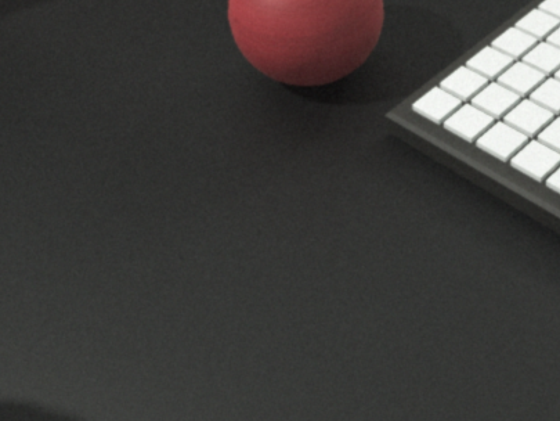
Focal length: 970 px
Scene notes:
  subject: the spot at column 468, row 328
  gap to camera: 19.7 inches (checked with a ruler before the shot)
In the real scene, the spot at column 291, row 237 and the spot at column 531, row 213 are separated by 5.4 inches, point to point.
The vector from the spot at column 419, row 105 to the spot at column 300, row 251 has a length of 4.6 inches.
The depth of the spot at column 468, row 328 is 19.7 inches.
